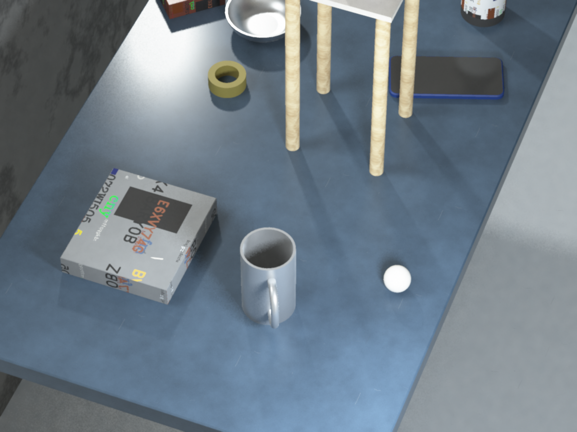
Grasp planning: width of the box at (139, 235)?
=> The span of the box at (139, 235) from edge to edge is 0.15 metres.
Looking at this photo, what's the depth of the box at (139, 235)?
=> Measured from the camera, the box at (139, 235) is 2.55 metres away.
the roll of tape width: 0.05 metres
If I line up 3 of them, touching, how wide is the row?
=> That would be 0.15 metres.
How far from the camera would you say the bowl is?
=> The scene depth at the bowl is 2.87 metres.
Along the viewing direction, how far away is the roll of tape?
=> The roll of tape sits 2.8 metres from the camera.
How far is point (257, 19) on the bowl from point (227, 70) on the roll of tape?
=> In the real scene, point (257, 19) on the bowl and point (227, 70) on the roll of tape are separated by 0.11 metres, point to point.
